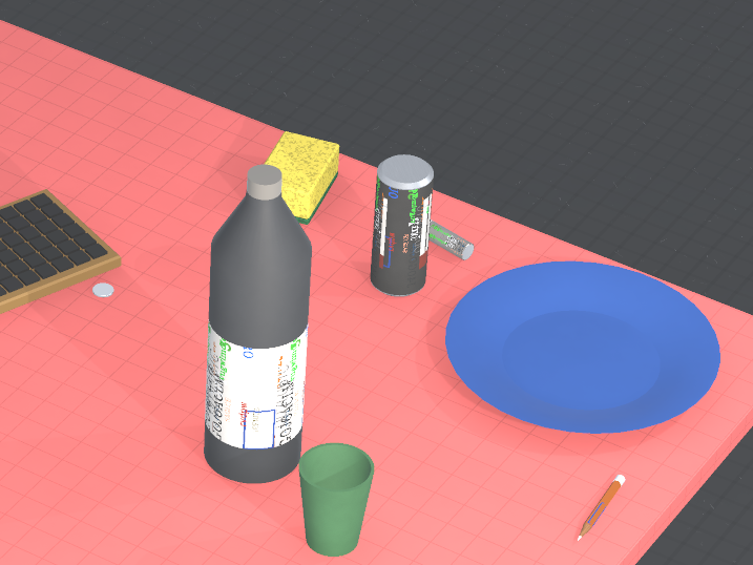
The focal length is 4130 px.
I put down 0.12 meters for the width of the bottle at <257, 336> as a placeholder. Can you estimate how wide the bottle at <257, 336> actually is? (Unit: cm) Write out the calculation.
Distance from the camera: about 361.4 cm
Edges: (208, 322), (306, 326)
Span in pixels = sqrt((306 - 208)^2 + (326 - 322)^2) = 98 px
Real span = distance from the camera * span in pixels / focal length = 361.4 * 98 / 4130 = 8.6 cm
